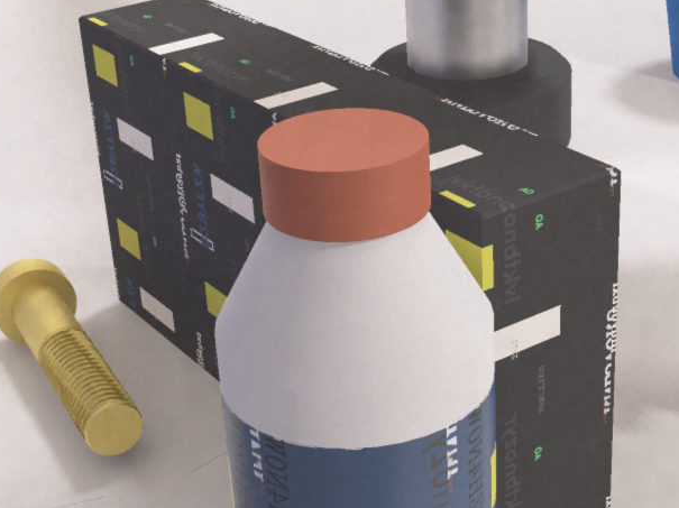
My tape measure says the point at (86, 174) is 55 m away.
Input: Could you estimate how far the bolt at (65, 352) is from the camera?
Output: About 38.5 centimetres
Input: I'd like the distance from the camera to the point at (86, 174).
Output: 55 m can't be right. It looks like about 55 centimetres.
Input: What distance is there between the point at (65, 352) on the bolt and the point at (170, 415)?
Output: About 3.3 centimetres
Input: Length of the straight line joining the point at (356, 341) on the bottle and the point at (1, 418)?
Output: About 18.2 centimetres
